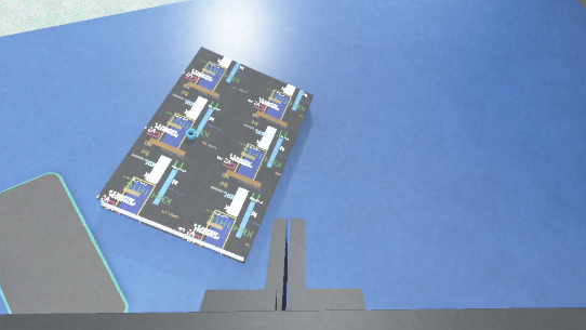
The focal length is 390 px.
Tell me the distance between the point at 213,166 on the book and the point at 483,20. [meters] 0.579 meters
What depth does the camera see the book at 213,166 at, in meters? 0.414 meters
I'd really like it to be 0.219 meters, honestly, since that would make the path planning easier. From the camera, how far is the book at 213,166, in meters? 0.414 meters
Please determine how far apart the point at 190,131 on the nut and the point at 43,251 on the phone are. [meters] 0.172 meters
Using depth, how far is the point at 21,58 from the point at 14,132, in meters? 0.097 meters
